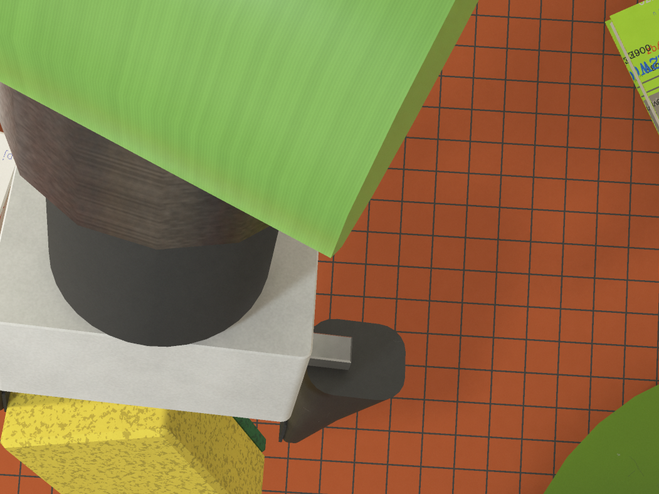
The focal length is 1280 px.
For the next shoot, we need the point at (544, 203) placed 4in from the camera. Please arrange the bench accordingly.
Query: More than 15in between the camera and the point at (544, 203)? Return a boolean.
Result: true
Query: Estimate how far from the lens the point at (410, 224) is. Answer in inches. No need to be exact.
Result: about 24in
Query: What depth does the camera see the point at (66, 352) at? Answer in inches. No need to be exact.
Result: about 13in
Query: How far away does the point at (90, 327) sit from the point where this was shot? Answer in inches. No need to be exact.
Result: about 13in
